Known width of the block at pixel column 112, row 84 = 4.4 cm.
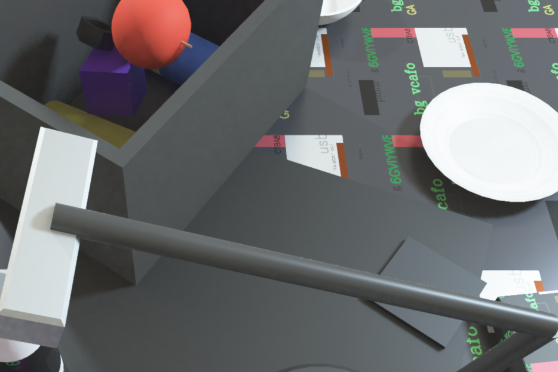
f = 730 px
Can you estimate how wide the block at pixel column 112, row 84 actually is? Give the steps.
Actual size ~ 4.4 cm (your figure)
There's nothing to calculate: the width is 4.4 cm.
